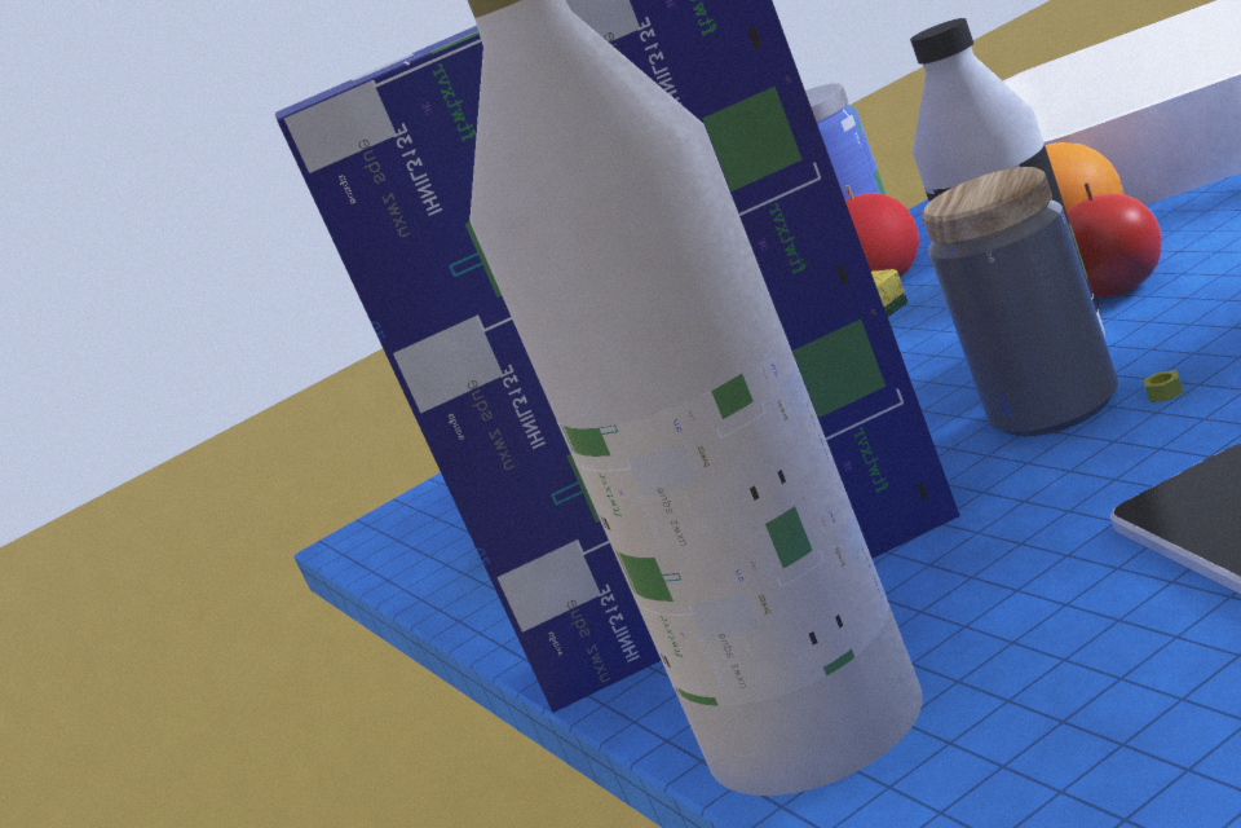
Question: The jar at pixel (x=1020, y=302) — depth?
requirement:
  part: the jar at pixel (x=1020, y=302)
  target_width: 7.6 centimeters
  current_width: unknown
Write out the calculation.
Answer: Physical size ≈ 6.5 cm
Endpoints: (954, 325), (1085, 281)
Size in pixels = sqrt((1085 - 954)^2 + (325 - 281)^2) = 138 px
Focal length ≈ 1650 px
Depth = focal length * physical size / size in pixels = 1650 * 6.5 / 138 = 77.7 cm
